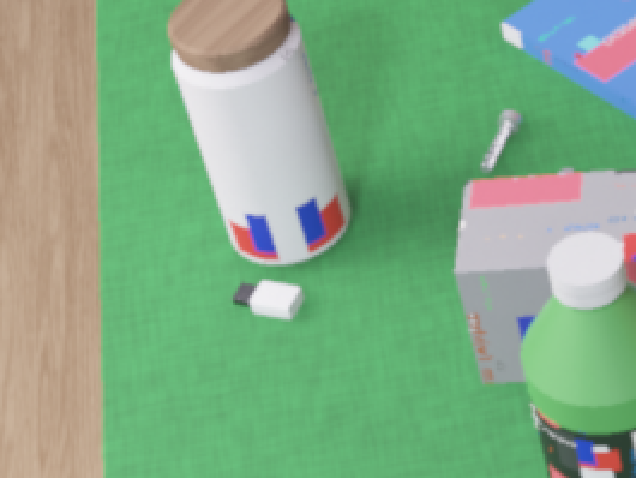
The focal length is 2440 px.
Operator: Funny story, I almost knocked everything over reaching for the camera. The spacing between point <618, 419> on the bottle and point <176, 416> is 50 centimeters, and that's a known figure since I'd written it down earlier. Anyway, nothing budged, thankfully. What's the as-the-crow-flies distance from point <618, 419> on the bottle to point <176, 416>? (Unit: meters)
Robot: 0.5 m.
